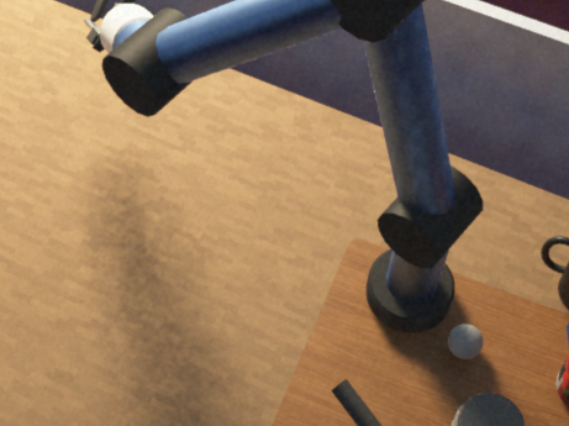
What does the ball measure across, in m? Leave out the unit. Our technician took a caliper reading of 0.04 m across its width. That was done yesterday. 0.04
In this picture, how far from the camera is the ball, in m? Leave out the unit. 1.41
